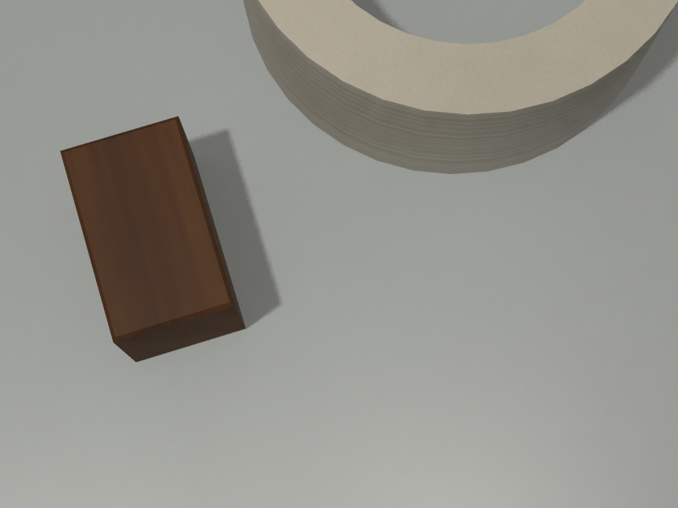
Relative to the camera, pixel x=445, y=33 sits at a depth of 0.346 m.
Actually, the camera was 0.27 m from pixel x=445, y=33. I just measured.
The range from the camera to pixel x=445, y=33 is 0.27 m.
